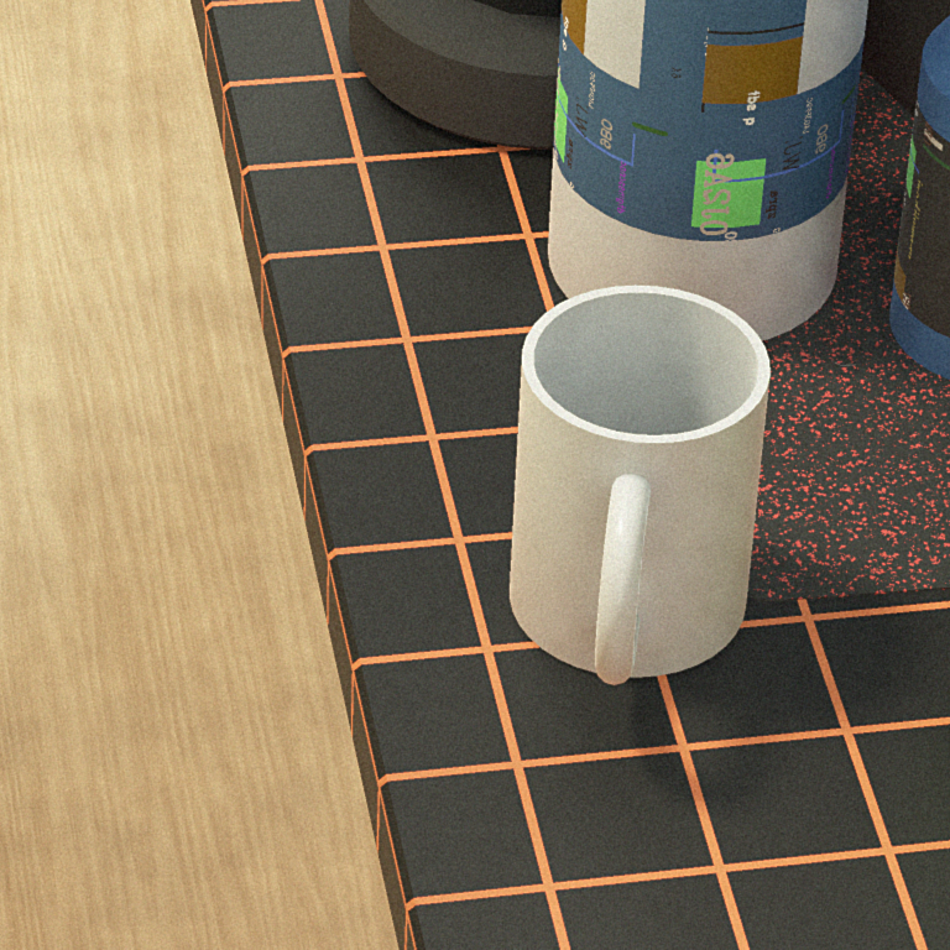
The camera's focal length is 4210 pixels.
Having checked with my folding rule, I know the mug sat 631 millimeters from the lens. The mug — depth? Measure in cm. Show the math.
Depth ~ 63.1 cm (your figure)
No estimate is needed, so the answer is 63.1 cm.
